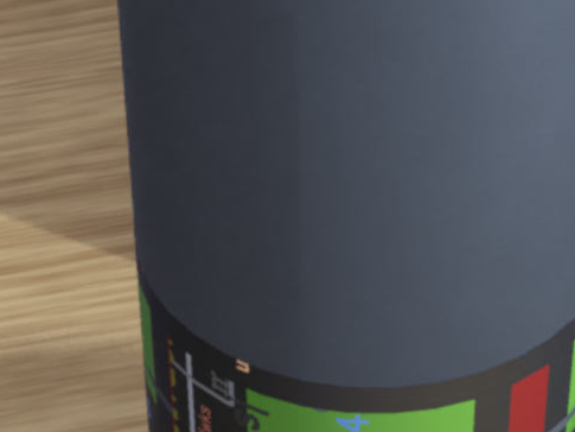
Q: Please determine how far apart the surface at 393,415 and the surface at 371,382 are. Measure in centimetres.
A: ~1 cm
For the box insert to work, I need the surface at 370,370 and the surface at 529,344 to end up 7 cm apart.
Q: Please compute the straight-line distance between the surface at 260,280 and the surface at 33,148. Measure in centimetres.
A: About 32 cm, straight-line.
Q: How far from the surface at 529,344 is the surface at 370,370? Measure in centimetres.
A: Around 3 cm, point to point.
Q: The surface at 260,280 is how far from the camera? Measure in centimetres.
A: It's about 39 cm away.
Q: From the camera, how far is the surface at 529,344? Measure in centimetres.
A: 40 cm from the camera.
